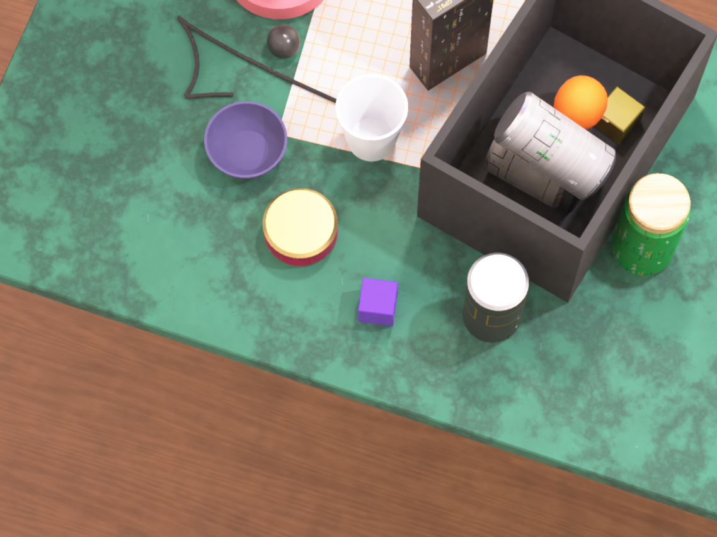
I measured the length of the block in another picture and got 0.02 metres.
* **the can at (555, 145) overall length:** 0.13 metres
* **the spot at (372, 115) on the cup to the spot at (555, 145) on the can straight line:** 0.27 metres
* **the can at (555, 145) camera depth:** 2.13 metres
